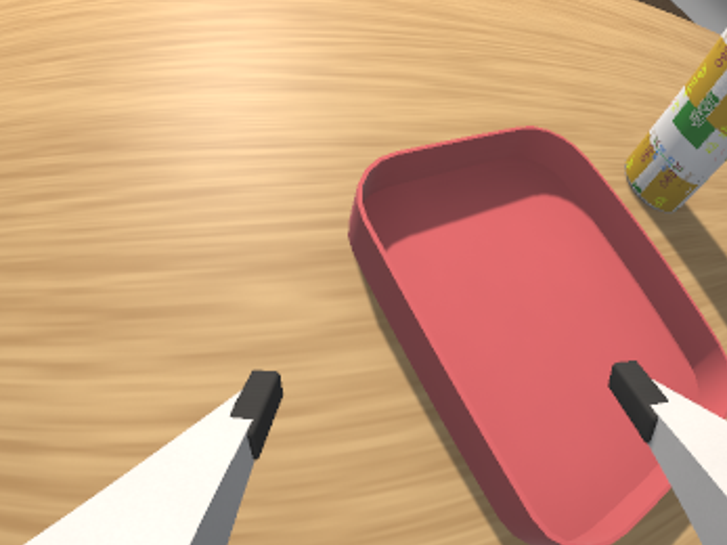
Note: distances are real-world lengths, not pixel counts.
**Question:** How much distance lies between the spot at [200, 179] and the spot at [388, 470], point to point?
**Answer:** about 159 mm

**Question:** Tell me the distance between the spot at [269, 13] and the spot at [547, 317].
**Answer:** about 285 mm

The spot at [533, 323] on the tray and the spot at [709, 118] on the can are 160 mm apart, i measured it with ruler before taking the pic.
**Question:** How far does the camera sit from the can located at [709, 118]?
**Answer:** about 190 mm

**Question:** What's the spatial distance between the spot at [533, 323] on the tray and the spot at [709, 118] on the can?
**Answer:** 160 mm

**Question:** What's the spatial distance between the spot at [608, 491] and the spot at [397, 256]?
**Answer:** about 145 mm

